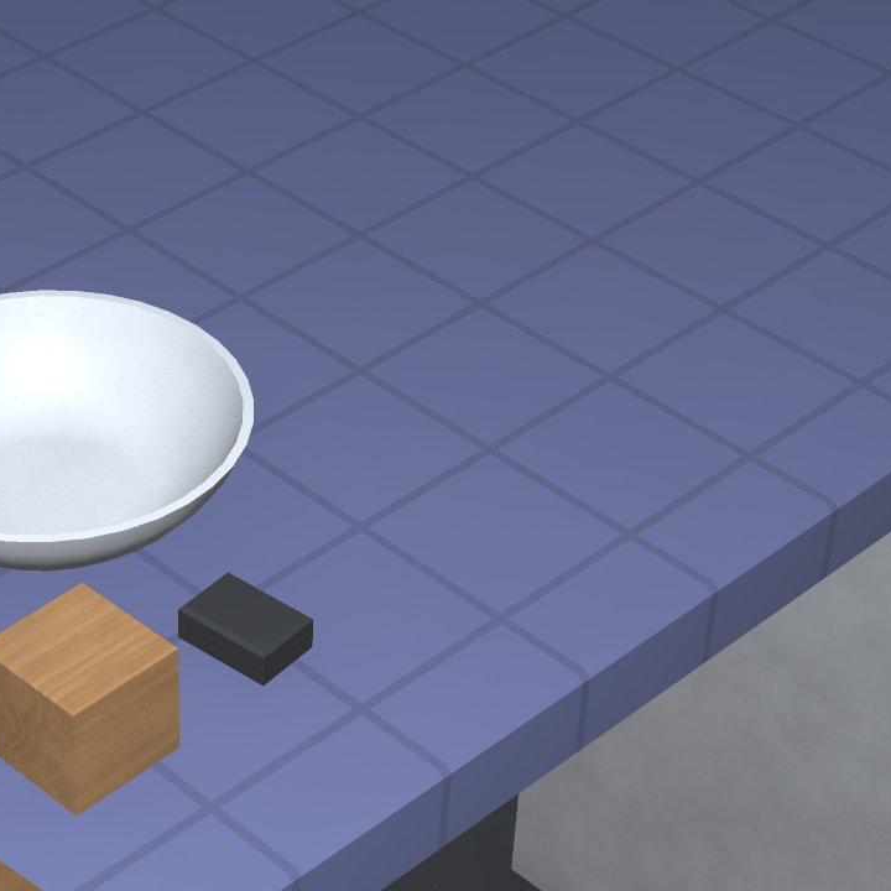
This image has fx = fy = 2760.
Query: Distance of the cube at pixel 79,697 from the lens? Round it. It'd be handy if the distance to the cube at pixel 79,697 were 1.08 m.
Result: 0.67 m
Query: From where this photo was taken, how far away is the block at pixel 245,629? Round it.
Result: 0.72 m
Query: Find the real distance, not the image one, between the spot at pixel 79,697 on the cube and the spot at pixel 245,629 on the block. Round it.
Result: 0.07 m
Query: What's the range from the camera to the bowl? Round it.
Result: 0.81 m
